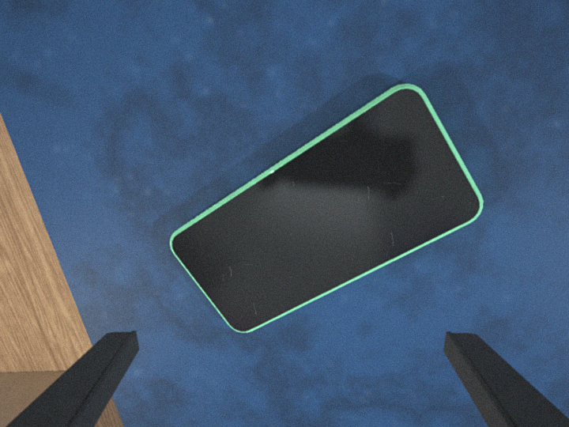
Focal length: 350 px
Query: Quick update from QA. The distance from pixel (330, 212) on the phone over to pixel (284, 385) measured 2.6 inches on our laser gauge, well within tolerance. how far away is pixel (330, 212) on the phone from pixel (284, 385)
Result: 2.6 inches.
